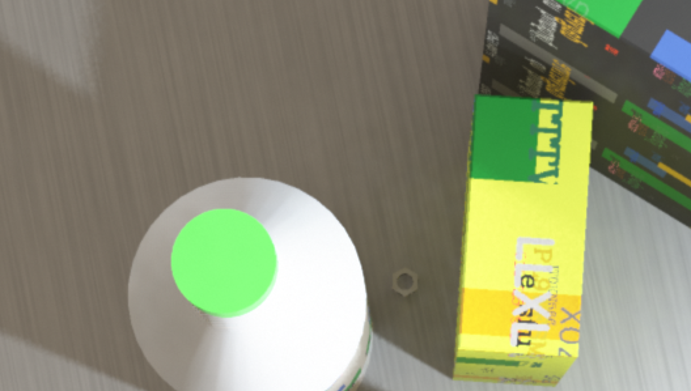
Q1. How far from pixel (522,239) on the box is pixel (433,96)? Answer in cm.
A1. Approx. 19.6 cm.

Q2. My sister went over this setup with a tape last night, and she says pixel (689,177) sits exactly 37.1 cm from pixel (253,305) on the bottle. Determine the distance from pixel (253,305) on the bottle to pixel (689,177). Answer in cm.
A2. 37.1 cm.

